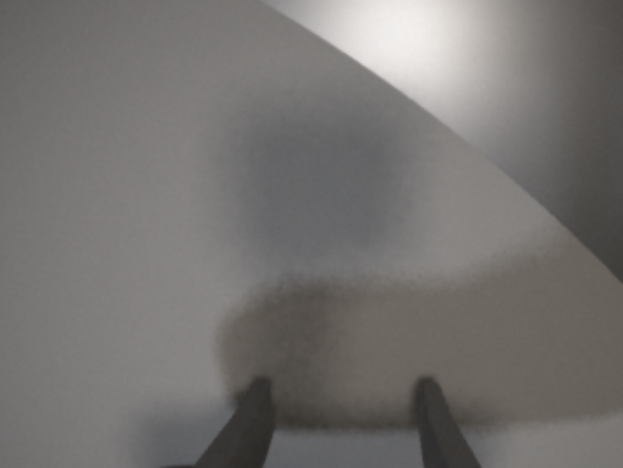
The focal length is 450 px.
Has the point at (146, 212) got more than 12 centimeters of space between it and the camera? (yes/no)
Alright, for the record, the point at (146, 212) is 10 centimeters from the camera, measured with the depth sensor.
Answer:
No.
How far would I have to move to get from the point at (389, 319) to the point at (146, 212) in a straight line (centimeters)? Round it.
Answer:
6 centimeters.
